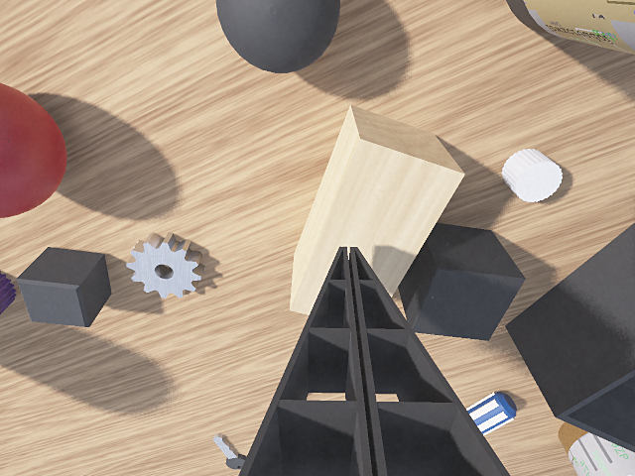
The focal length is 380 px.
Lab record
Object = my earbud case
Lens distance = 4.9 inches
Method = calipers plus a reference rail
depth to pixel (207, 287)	8.5 inches
